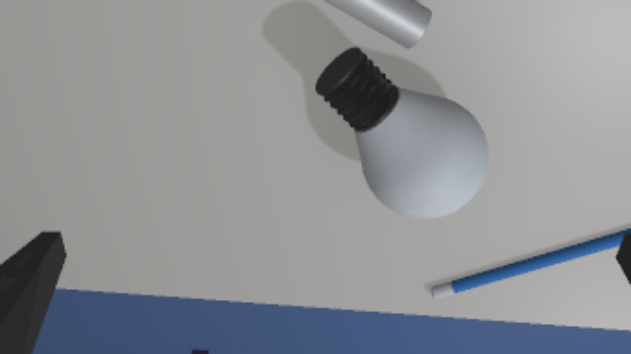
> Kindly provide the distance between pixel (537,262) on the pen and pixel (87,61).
About 10.1in apart.
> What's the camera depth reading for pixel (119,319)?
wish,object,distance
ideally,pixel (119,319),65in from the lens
I'd say 63.5in.
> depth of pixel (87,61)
The depth is 11.2in.
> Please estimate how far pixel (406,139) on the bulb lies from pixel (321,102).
About 2.3in.
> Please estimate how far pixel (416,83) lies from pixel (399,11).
Close to 1.8in.
